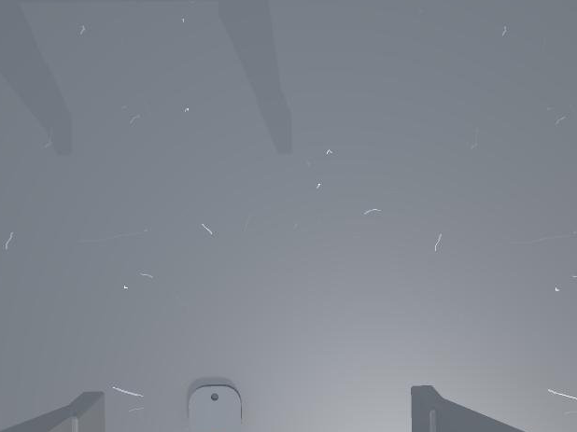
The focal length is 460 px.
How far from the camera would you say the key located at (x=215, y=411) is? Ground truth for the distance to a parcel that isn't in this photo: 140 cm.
24 cm

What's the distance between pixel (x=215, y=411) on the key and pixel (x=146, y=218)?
11 cm

